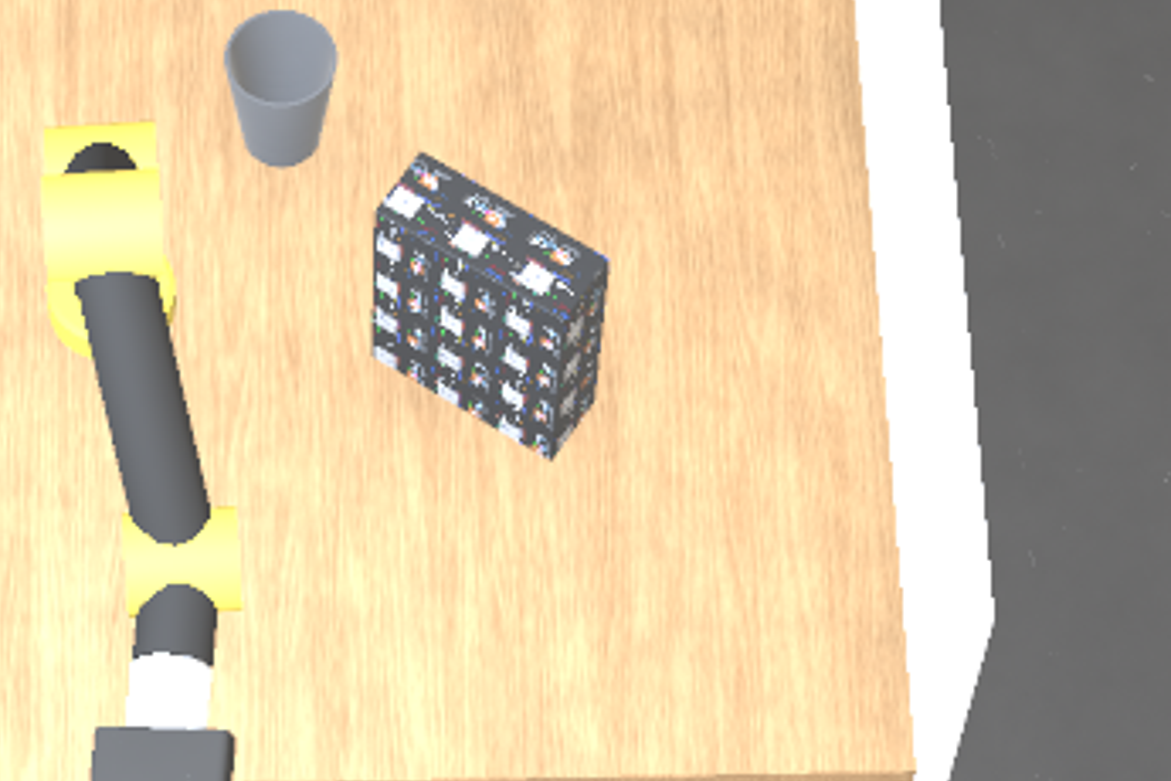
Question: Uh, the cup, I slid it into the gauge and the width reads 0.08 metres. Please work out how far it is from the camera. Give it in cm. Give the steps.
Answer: Actual size = 8.0 cm (as stated)
Endpoints: (232, 88), (330, 88)
Size in the image = 330 - 232 = 98 px
Focal length ~ 4970 px
Distance from the camera = focal length * actual size / size in the image = 4970 * 8.0 / 98 = 405.7 cm
